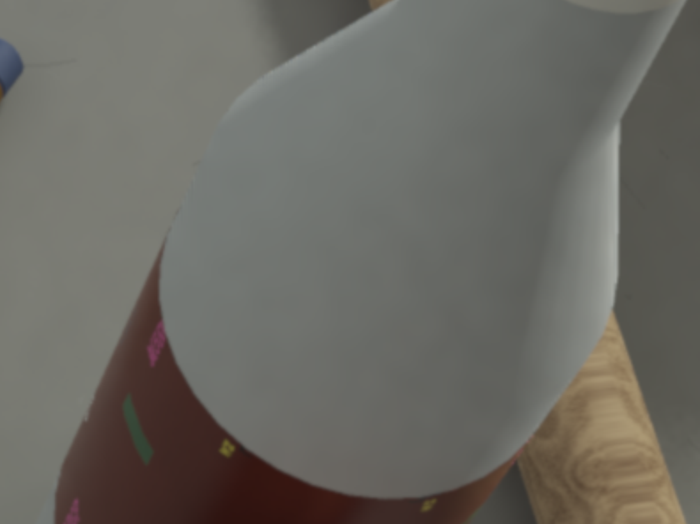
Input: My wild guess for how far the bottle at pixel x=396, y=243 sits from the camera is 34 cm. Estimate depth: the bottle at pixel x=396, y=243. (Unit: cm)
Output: about 41 cm
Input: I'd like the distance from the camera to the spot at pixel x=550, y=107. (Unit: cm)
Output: about 38.9 cm
